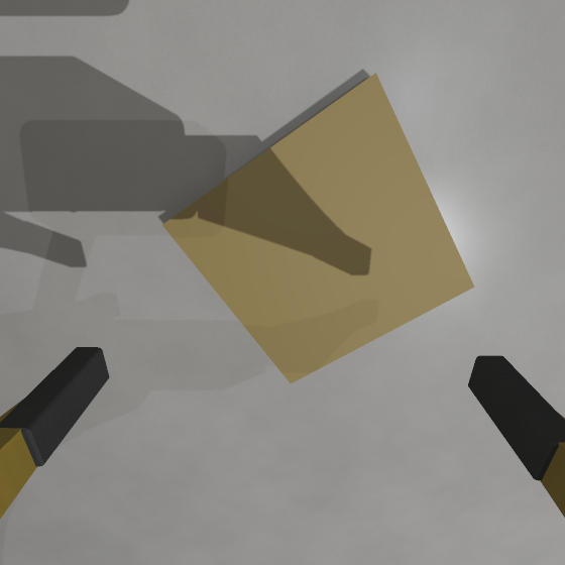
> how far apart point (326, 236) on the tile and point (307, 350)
about 0.056 m
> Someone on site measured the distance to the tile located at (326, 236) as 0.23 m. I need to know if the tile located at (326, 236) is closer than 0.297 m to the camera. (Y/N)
Y
